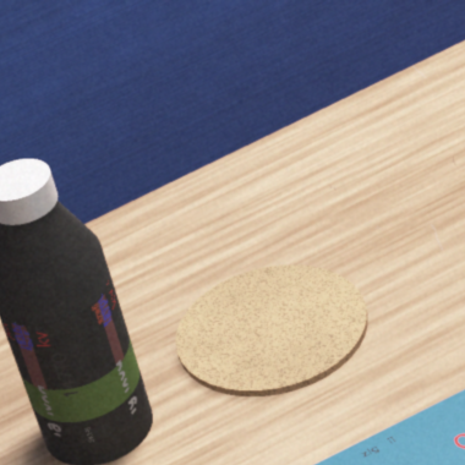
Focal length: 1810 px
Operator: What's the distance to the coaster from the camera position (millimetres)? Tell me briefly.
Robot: Measured from the camera, the coaster is 880 millimetres away.
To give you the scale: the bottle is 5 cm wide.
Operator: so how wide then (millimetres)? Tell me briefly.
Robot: For the bottle, the width is 50 millimetres.
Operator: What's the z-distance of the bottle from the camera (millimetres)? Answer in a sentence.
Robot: Relative to the camera, the bottle sits at a depth of 764 millimetres.
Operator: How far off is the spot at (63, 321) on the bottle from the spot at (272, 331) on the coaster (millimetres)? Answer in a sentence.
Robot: In the real scene, the spot at (272, 331) on the coaster and the spot at (63, 321) on the bottle are separated by 130 millimetres, point to point.
